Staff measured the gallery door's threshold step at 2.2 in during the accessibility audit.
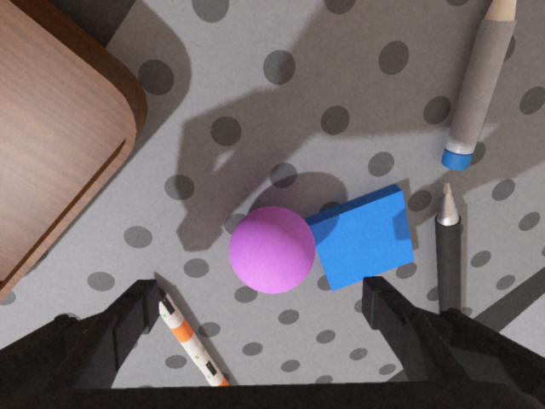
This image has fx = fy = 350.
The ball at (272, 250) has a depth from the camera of 6.1 in.
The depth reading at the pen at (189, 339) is 8.6 in.
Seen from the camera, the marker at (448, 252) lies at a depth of 8.3 in.
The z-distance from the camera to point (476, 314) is 10.5 in.
